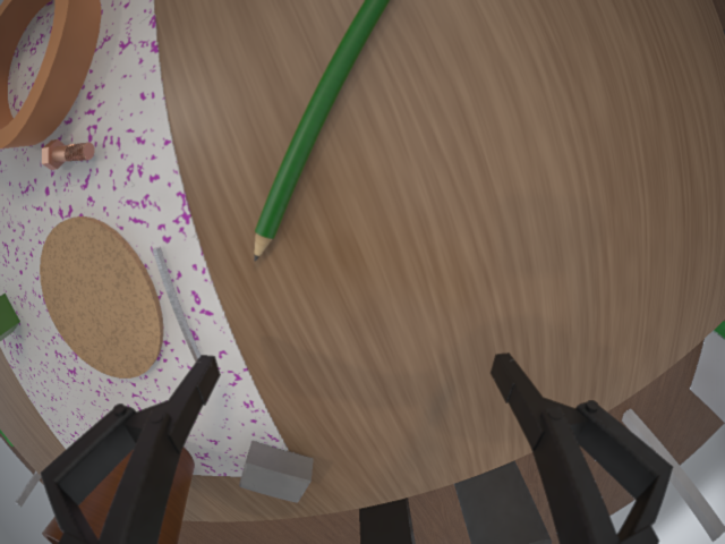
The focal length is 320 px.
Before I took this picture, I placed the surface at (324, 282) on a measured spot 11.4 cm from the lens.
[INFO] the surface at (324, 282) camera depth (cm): 11.4
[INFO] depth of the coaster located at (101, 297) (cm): 10.8
